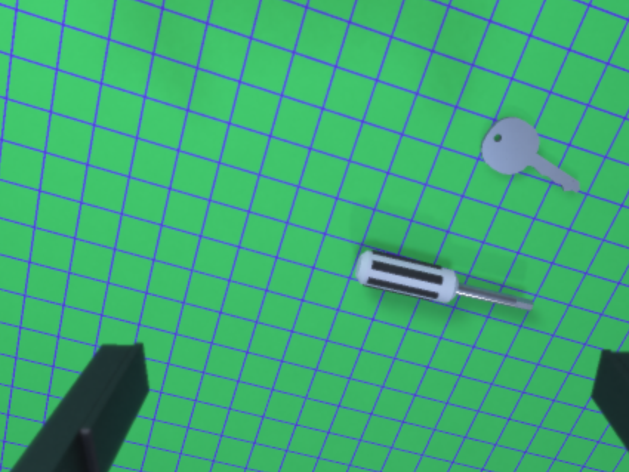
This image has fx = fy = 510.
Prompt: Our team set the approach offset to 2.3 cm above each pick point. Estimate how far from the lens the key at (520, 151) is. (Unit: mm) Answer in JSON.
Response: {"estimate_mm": 249}

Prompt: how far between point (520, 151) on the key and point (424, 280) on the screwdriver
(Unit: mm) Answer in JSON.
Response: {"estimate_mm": 80}

